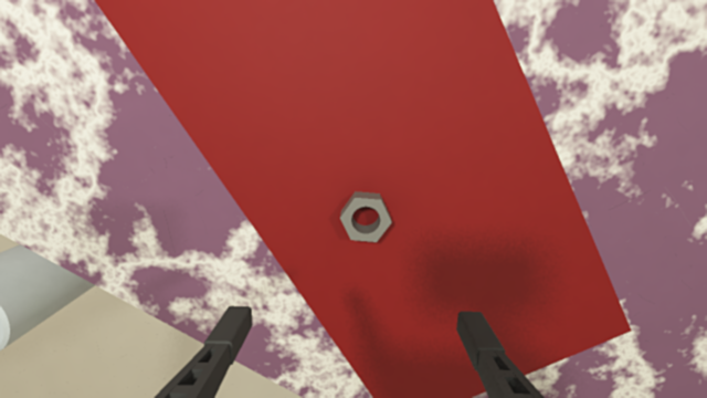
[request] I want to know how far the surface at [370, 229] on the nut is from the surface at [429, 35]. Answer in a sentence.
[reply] My estimate is 17 cm.
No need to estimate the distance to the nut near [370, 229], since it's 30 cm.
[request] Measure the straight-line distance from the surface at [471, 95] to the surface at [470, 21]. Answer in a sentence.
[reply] It comes to 6 cm.
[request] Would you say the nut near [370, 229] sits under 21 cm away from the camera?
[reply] No
